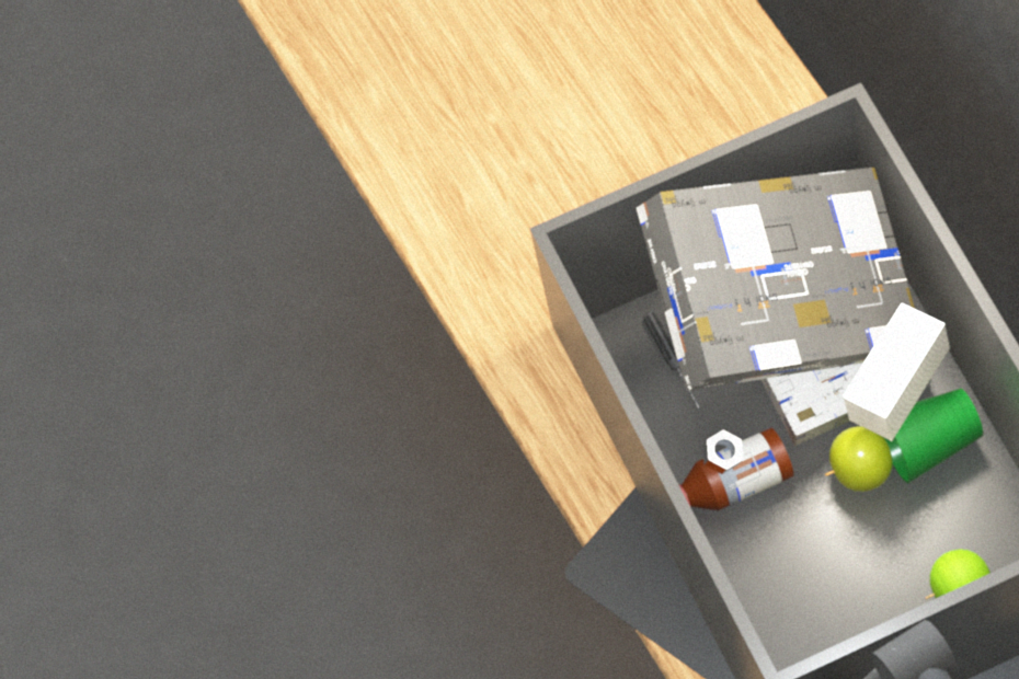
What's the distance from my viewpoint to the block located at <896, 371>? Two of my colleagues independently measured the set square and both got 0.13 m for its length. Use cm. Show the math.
Physical size: about 13.7 cm
Opposite edges: (862, 426), (930, 317)
Apparent size = sqrt((930 - 862)^2 + (426 - 317)^2) = 128 px
Focal length: about 3060 px
Depth = focal length * physical size / apparent size = 3060 * 13.7 / 128 = 327.5 cm
